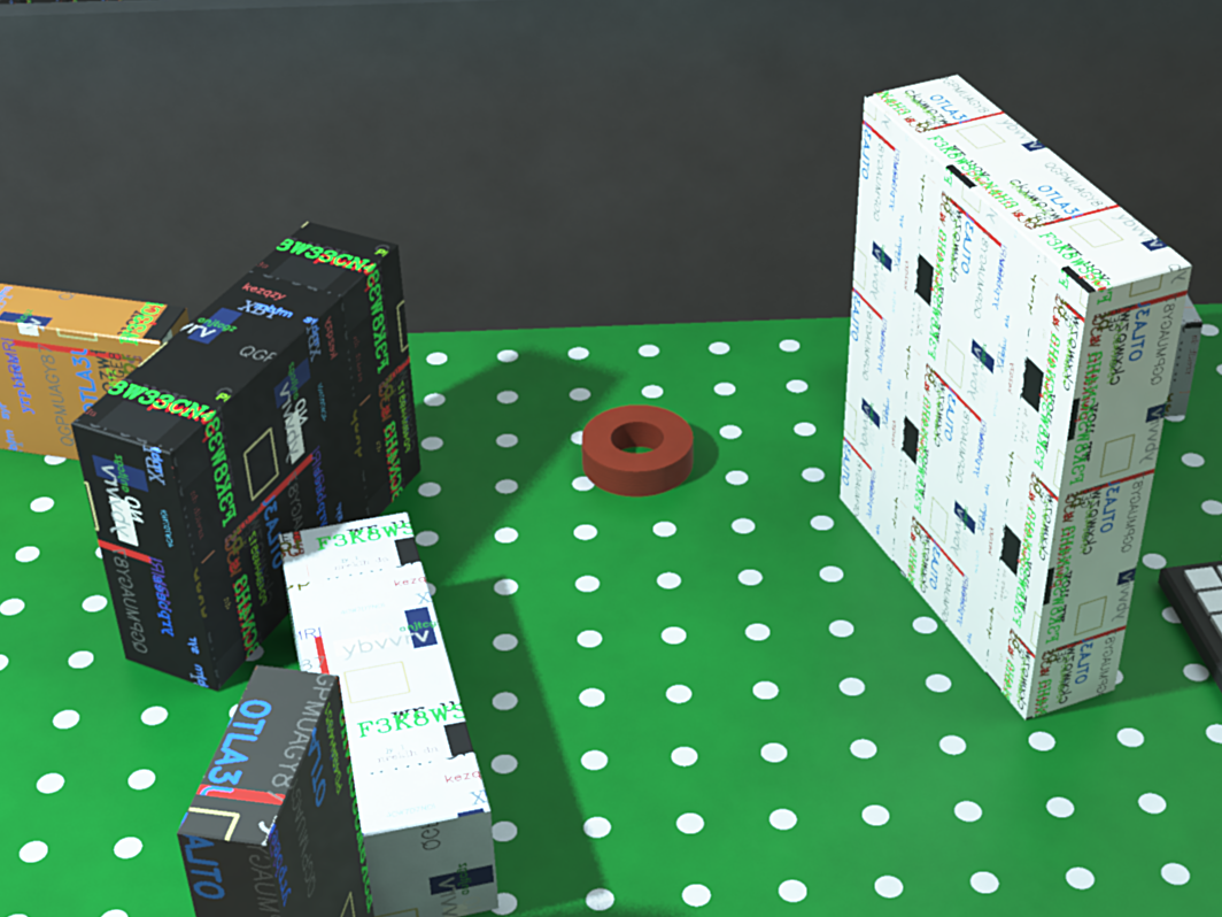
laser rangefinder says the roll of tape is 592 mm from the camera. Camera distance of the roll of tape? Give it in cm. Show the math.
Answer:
Distance ≈ 59.2 cm (your figure)
There's nothing to calculate: the depth is 59.2 cm.
